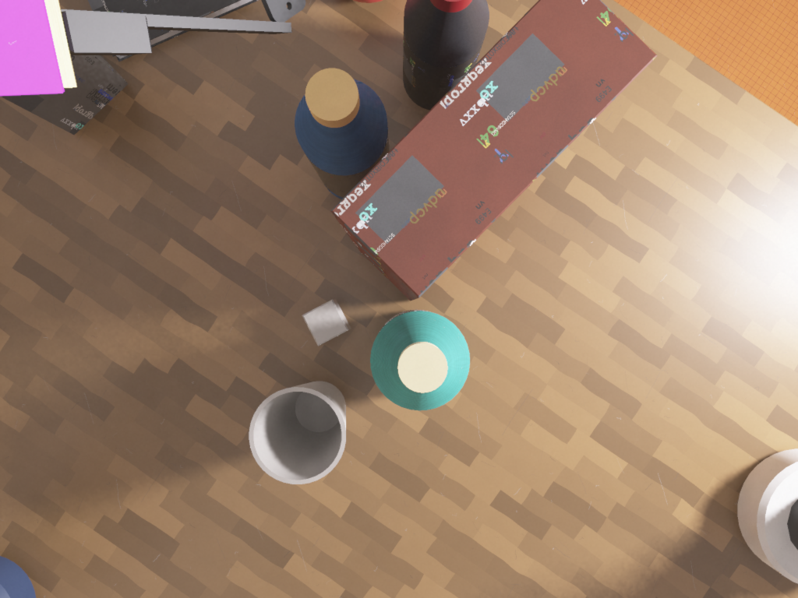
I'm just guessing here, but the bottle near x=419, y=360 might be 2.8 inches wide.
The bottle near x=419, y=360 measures 2.6 inches across.
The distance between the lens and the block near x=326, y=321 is 18.8 inches.
